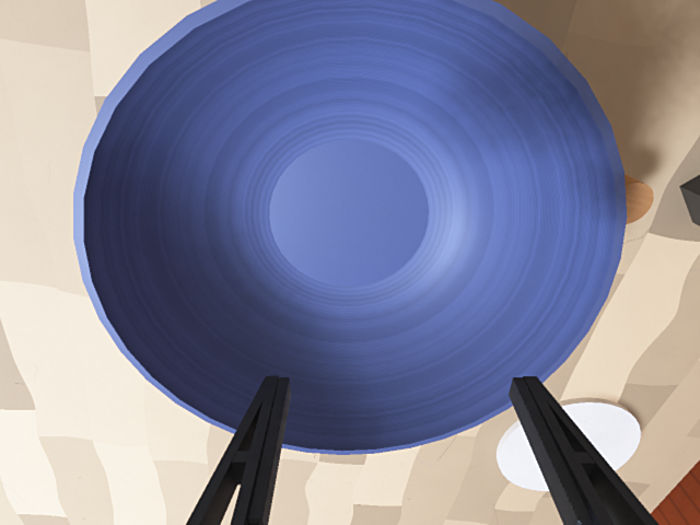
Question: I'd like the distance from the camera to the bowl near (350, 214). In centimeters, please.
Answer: 19 cm.

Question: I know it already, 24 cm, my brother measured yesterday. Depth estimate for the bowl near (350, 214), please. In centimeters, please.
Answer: 24 cm.

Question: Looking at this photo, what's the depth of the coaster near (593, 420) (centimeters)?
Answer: 33.8 cm.

